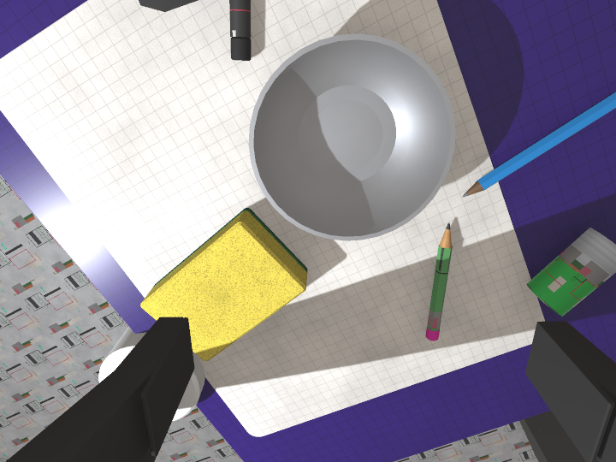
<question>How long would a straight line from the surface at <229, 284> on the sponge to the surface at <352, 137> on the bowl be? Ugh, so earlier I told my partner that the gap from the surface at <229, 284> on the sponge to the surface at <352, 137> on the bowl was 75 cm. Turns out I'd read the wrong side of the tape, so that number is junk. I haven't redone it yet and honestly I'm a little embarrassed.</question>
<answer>Approximately 13.8 cm</answer>
